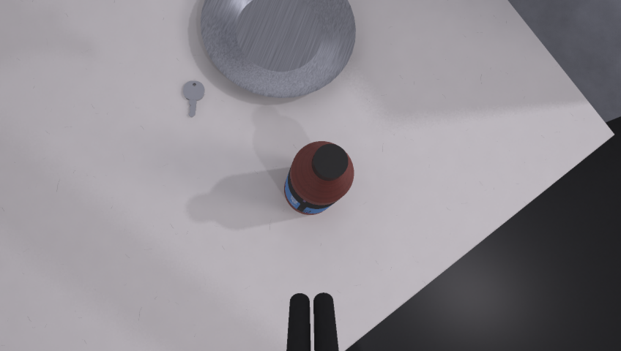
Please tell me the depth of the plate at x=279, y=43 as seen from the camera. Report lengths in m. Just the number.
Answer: 0.535
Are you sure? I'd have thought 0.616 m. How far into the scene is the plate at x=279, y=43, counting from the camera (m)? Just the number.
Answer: 0.535
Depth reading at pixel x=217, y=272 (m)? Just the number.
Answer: 0.475
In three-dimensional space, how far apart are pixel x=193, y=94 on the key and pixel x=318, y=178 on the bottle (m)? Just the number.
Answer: 0.217
